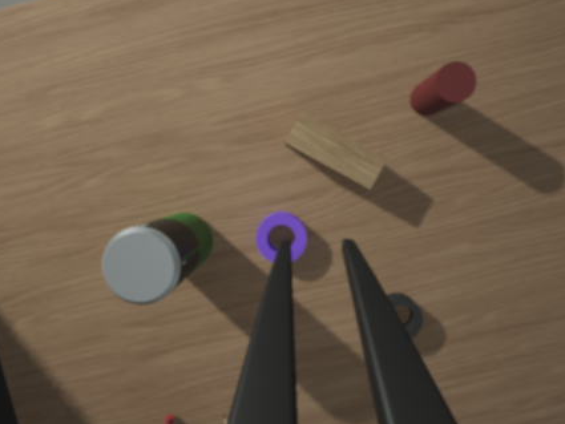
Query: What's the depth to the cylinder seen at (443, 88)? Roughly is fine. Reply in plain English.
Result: The cylinder seen at (443, 88) sits about 12 in away.
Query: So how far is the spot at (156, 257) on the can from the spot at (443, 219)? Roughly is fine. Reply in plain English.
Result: I'd say 12 in.
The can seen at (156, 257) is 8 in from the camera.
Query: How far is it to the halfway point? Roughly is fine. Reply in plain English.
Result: That would be 4 in.
